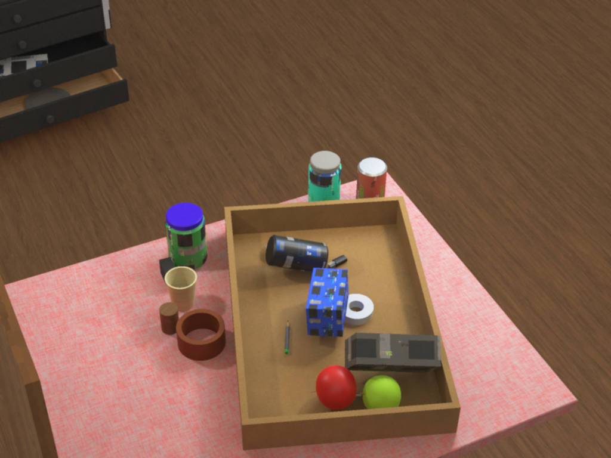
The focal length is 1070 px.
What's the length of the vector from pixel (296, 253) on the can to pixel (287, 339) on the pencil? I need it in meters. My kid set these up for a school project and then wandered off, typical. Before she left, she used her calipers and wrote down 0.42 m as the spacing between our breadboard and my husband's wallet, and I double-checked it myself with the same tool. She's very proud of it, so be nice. Looks like 0.19 m.
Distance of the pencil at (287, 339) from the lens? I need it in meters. Roughly 2.16 m.
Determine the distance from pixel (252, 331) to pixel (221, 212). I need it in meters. Just about 1.54 m.
